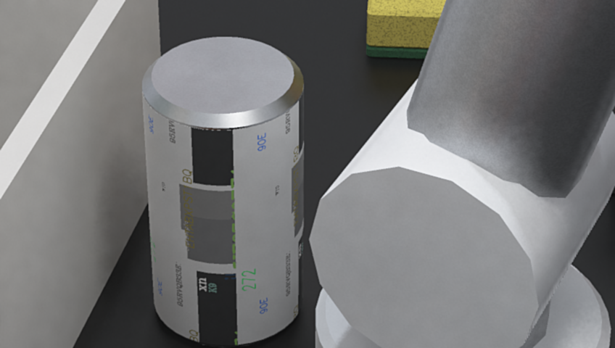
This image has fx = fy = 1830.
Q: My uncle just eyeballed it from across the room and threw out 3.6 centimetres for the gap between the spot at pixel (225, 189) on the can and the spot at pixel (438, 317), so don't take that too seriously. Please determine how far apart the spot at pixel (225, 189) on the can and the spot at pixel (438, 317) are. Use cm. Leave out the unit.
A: 10.4
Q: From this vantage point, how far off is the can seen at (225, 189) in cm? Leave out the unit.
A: 73.9
